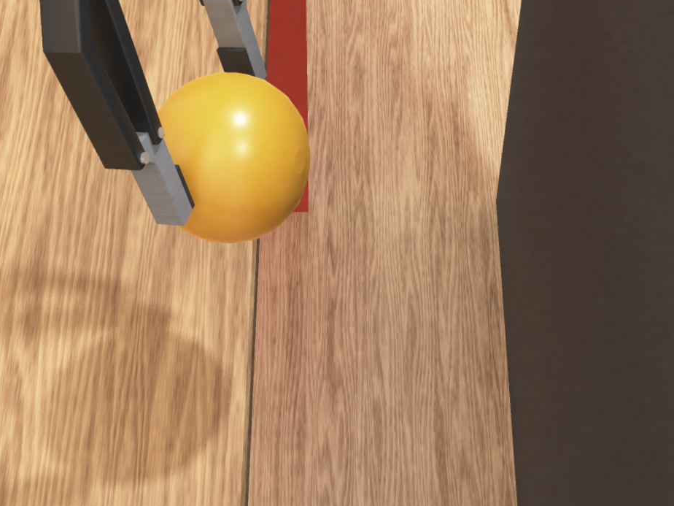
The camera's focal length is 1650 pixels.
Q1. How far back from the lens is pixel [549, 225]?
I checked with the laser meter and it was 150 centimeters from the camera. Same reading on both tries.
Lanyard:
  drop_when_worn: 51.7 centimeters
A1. 150 centimeters from the camera.

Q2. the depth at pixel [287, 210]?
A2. Depth: 71.7 centimeters.

